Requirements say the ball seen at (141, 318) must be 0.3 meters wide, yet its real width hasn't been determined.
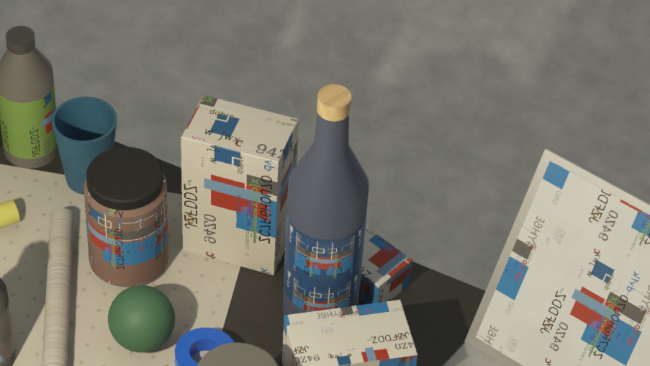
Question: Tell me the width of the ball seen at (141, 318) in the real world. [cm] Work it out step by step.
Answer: Distance from the camera: about 183.7 cm
Endpoints: (108, 319), (174, 319)
Size in pixels = 174 - 108 = 66 px
Focal length: about 1880 px
Physical size = distance from the camera * size in pixels / focal length = 183.7 * 66 / 1880 = 6.4 cm
